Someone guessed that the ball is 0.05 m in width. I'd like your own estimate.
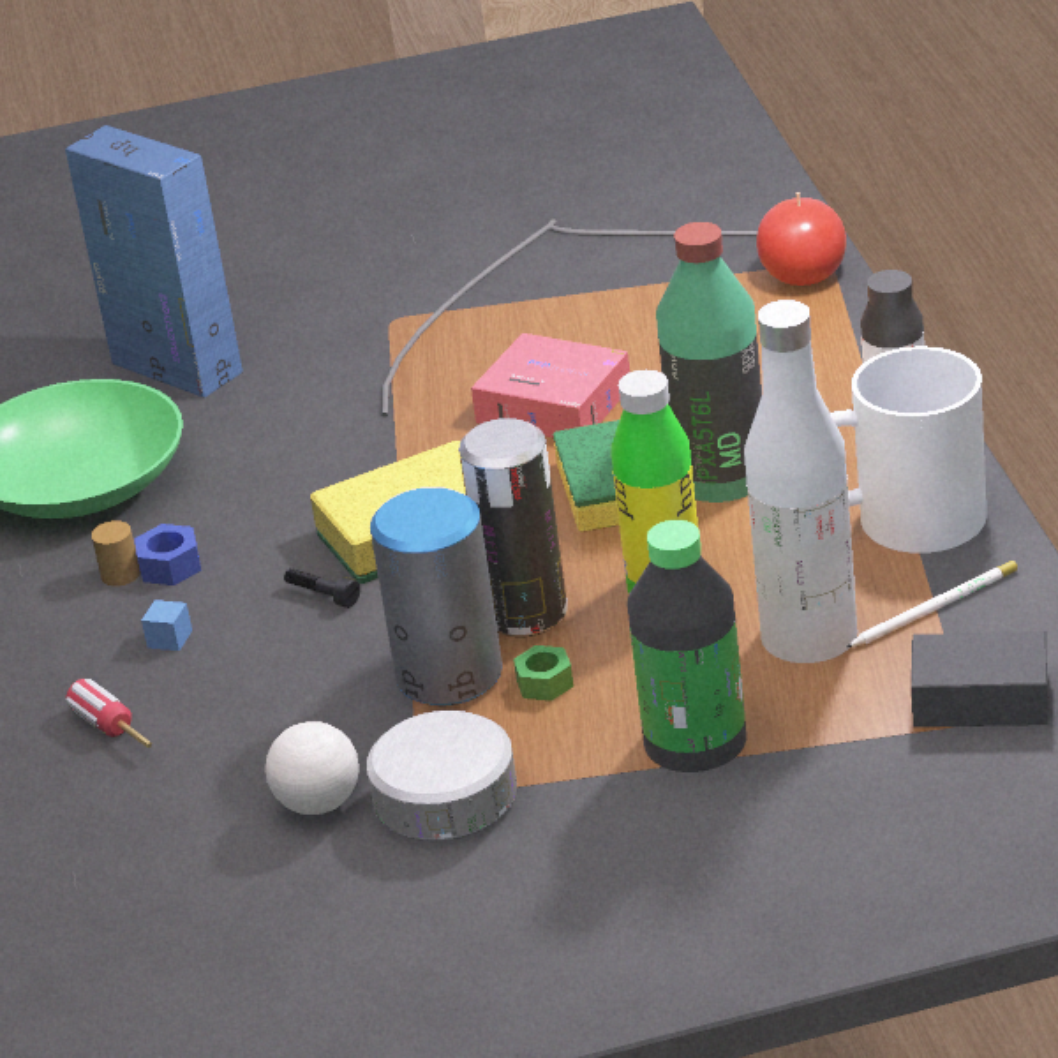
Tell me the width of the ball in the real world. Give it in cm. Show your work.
Distance: about 186.1 cm
Edges: (279, 736), (343, 799)
Span in the image = sqrt((343 - 279)^2 + (799 - 736)^2) = 90 px
Focal length: about 3220 px
True span = distance * span in the image / focal length = 186.1 * 90 / 3220 = 5.2 cm
